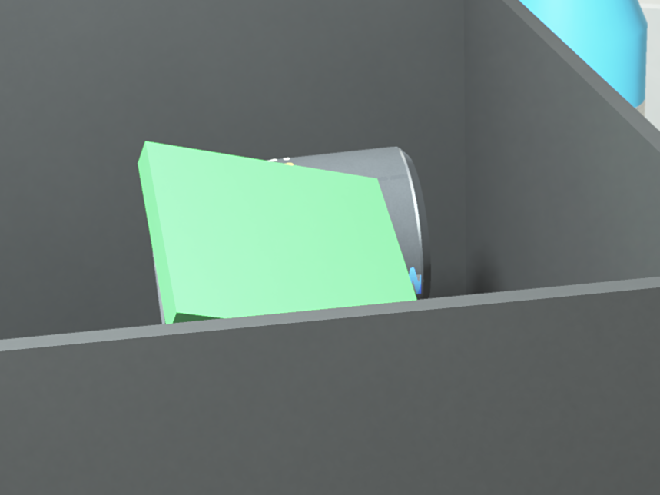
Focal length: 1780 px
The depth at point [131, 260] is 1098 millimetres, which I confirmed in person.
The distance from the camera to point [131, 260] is 1098 millimetres.
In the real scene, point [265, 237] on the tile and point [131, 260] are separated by 343 millimetres, point to point.
